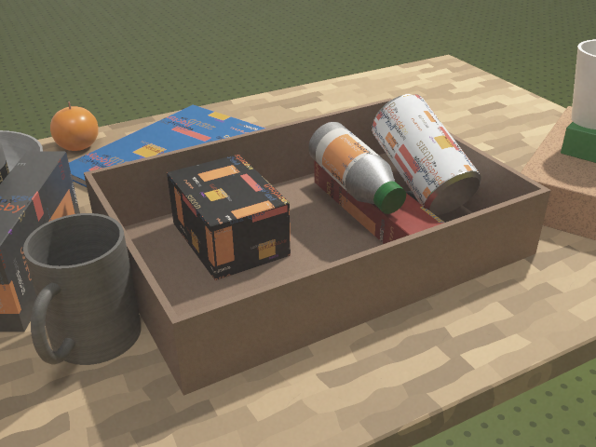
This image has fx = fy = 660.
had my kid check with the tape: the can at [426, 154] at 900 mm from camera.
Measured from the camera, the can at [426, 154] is 900 mm away.
